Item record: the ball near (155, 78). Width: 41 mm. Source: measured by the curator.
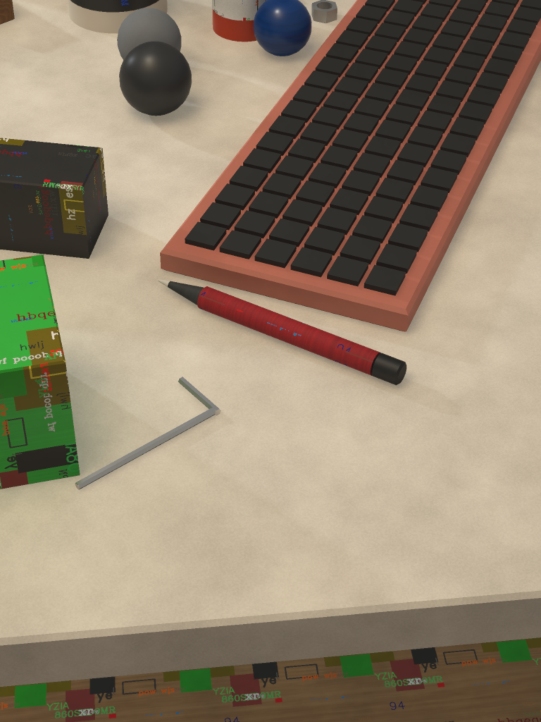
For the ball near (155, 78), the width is 41 mm.
